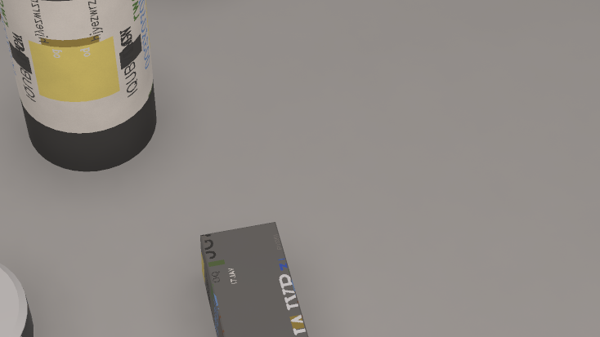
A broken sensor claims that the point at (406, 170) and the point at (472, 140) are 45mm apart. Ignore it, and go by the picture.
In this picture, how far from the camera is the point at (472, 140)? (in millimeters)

approximately 782mm

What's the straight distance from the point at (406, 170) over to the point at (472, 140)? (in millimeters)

approximately 54mm

